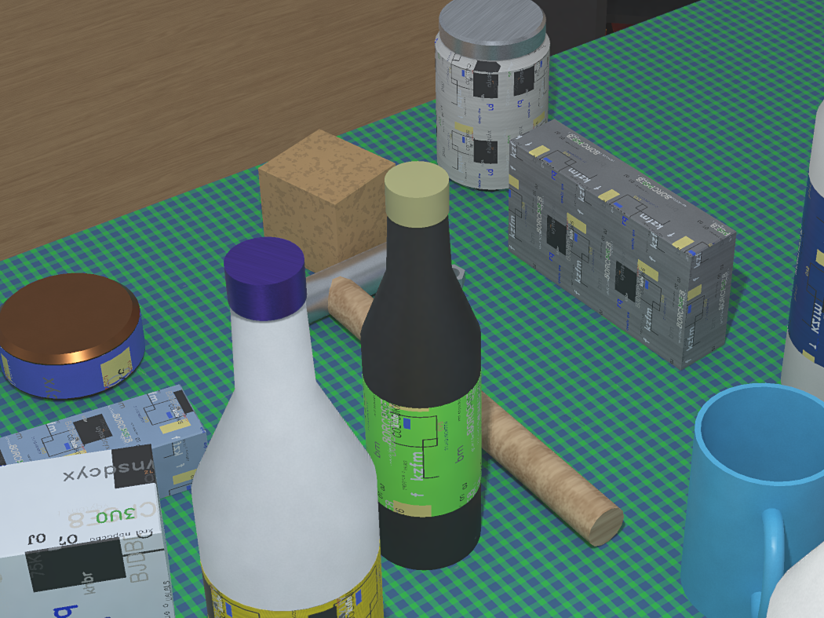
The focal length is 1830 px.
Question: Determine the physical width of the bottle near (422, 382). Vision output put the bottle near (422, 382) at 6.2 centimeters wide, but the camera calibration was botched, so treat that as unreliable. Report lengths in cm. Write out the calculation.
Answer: Depth ≈ 90.2 cm
Endpoints: (362, 365), (480, 365)
Size in the image = 480 − 362 = 118 px
True size = depth × size in the image / focal length = 90.2 × 118 / 1830 = 5.8 cm
